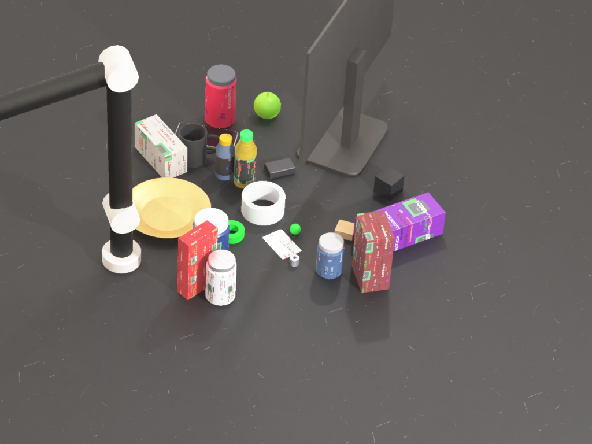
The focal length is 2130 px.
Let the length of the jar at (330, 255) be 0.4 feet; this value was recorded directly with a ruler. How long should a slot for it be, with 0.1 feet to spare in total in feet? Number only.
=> 0.5
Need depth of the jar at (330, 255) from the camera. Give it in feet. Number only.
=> 17.8
